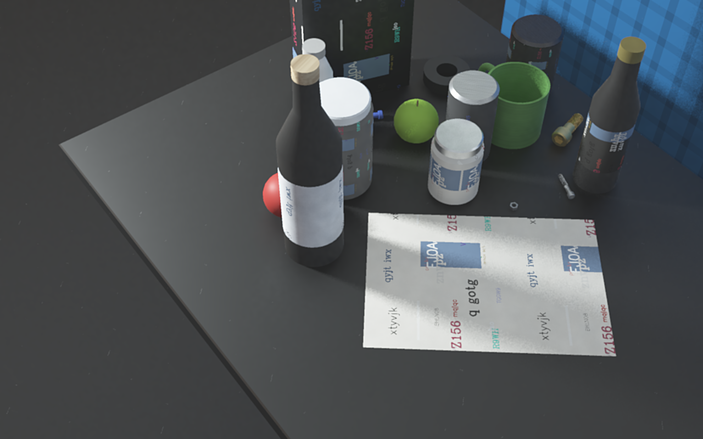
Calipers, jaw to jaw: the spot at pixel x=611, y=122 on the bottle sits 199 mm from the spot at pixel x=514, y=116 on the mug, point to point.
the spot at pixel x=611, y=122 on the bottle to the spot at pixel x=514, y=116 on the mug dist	199 mm.
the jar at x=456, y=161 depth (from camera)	1576 mm.
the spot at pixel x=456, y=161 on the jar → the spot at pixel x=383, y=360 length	365 mm.
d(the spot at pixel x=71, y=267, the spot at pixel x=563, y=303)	1970 mm.
